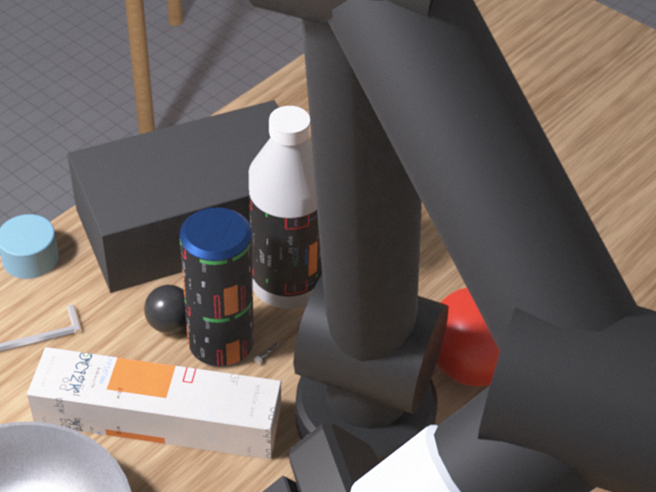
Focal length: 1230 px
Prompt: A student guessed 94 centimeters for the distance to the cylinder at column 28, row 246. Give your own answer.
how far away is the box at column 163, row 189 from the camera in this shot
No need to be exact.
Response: Roughly 102 centimeters

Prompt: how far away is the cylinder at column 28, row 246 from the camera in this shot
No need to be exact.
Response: Roughly 102 centimeters

